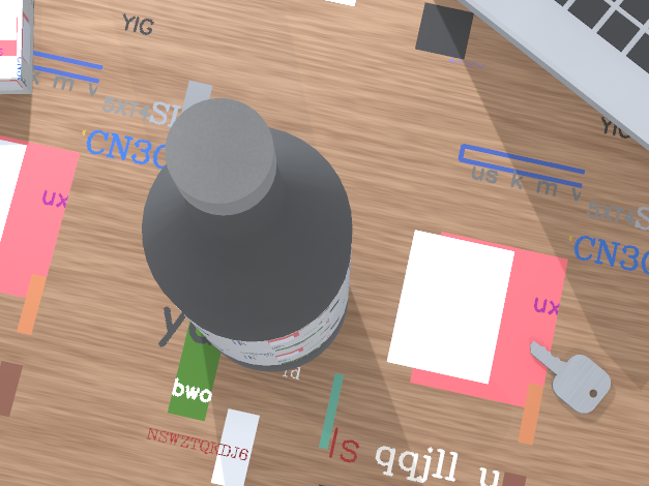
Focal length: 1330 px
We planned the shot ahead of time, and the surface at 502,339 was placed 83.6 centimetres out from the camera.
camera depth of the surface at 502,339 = 83.6 centimetres.
